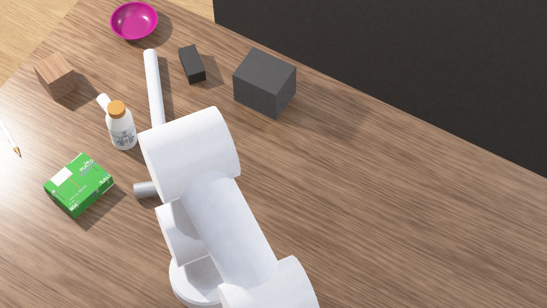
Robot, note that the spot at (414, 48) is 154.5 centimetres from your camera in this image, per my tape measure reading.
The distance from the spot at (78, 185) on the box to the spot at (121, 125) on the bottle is 9.1 centimetres.
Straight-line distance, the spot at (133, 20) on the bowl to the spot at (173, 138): 54.2 centimetres.
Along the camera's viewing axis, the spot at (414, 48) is 154.5 centimetres out.
